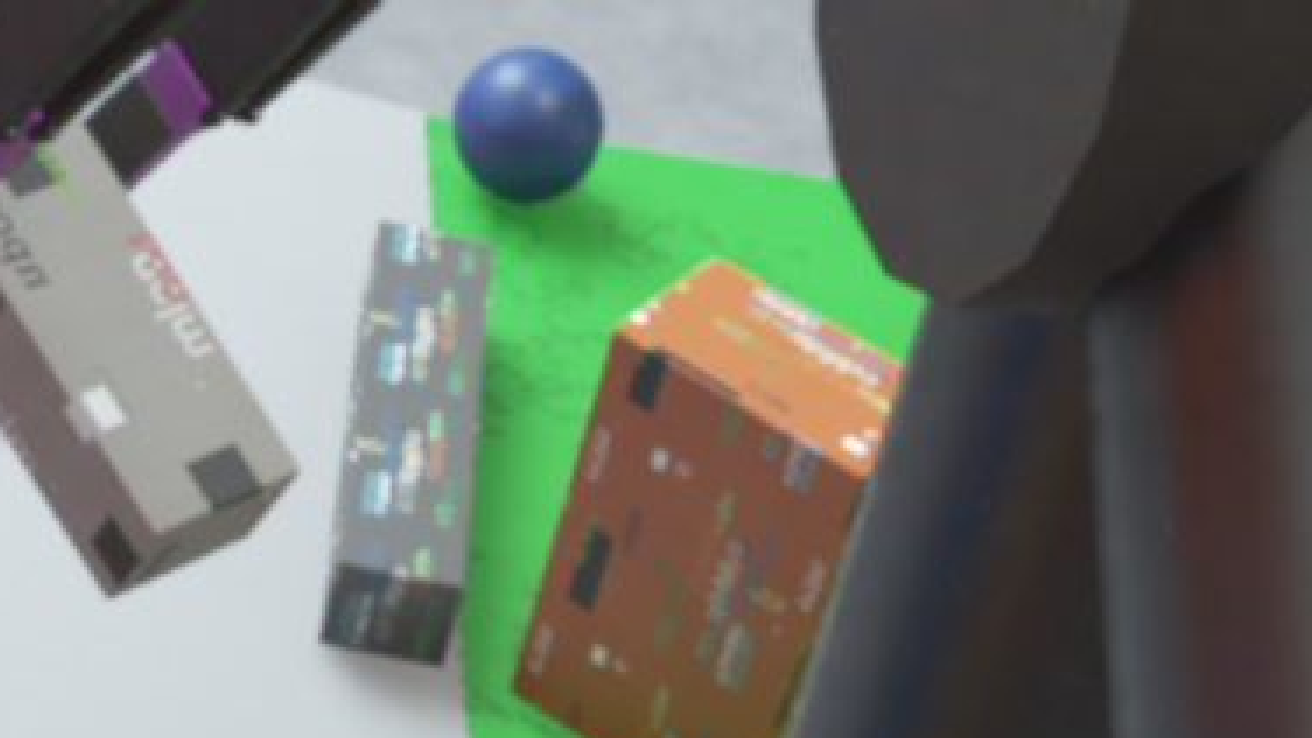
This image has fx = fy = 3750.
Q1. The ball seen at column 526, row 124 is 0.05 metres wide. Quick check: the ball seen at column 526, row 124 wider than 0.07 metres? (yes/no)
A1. no

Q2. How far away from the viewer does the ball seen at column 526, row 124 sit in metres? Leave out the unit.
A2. 1.24

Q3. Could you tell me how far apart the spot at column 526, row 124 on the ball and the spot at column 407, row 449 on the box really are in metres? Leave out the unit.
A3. 0.18

